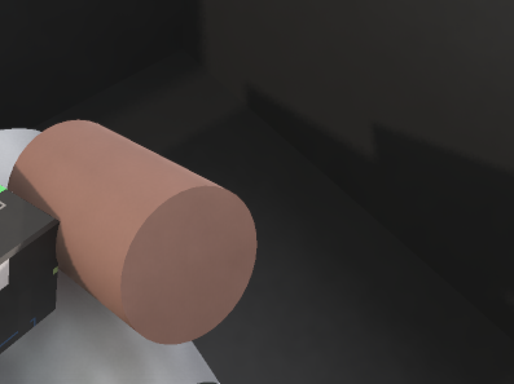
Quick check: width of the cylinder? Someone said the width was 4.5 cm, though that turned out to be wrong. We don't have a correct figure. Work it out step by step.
Depth ≈ 19.3 cm
Edges: (81, 287), (179, 165)
Span in pixels = √((179 - 81)² + (287 - 165)²) = 156 px
Focal length ≈ 950 px
Physical span = depth · span in pixels / focal length = 19.3 · 156 / 950 = 3.2 cm
